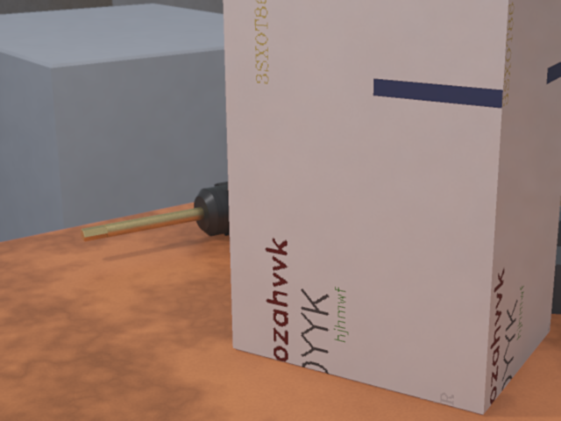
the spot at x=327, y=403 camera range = 284 mm
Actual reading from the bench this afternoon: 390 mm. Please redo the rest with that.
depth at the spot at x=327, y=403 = 390 mm
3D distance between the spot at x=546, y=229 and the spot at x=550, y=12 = 97 mm
